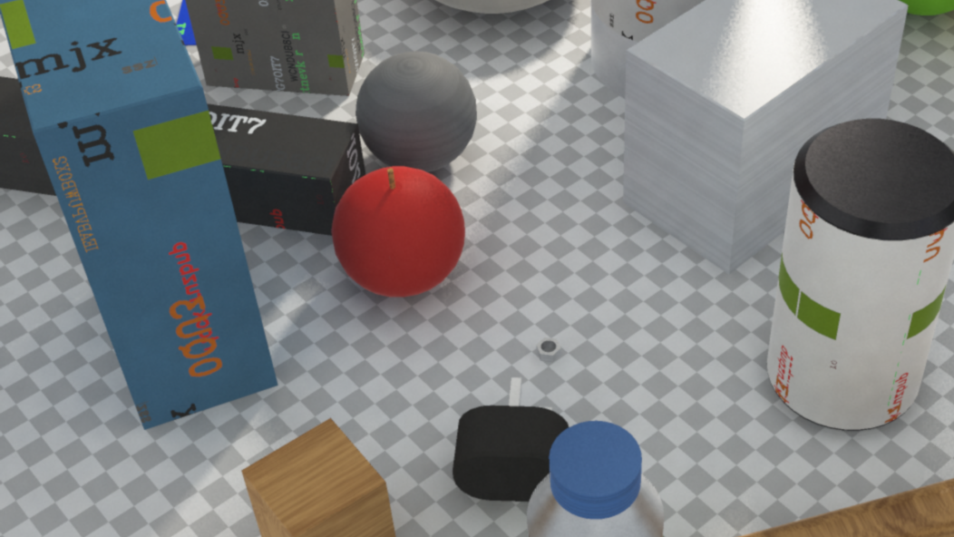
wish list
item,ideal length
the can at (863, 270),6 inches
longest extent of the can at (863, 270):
5 inches
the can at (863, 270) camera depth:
21 inches
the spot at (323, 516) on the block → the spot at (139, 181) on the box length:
5 inches
